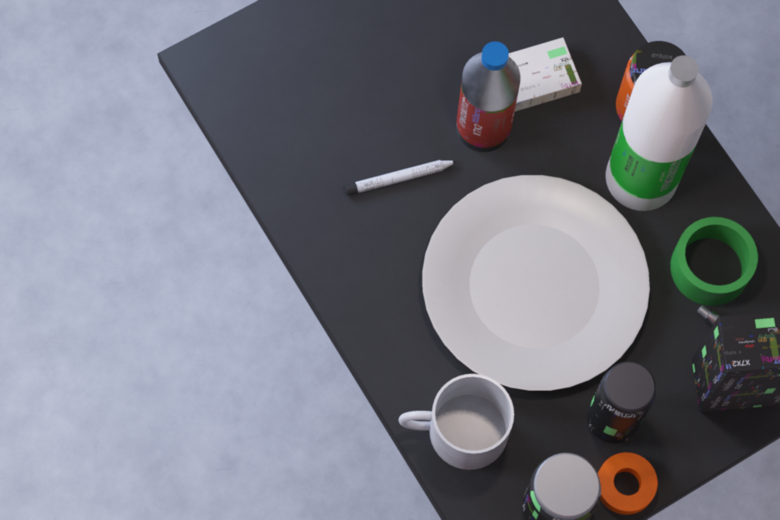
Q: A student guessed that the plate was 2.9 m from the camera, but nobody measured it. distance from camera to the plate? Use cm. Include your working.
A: True size ≈ 26.6 cm
Edge pixels: (423, 282), (648, 282)
Apparent size = 648 − 423 = 225 px
Focal length ≈ 1830 px
Distance from the camera = focal length × true size / apparent size = 1830 × 26.6 / 225 = 216.3 cm
